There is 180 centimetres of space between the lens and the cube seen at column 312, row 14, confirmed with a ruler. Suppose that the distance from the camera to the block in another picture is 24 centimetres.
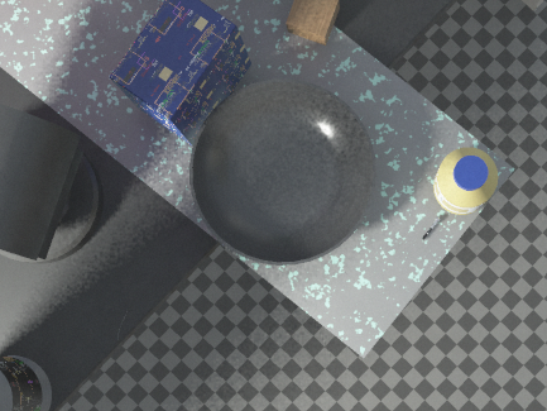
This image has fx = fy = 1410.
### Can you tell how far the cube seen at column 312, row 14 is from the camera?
180 centimetres

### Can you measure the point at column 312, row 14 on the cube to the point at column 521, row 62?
109 centimetres

